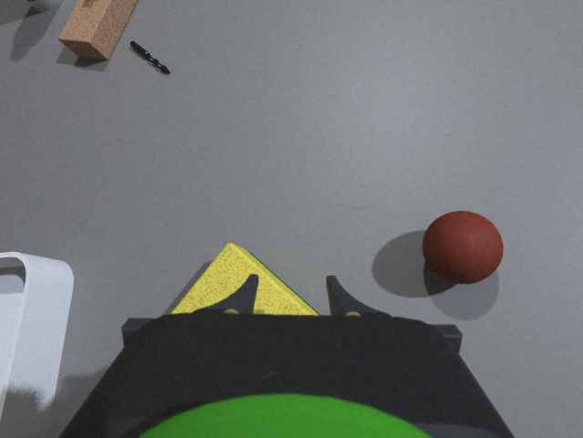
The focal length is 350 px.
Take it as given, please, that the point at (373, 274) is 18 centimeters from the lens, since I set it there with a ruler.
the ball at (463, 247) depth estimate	14.1 centimeters
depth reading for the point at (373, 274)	18 centimeters
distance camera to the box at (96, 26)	27.5 centimeters
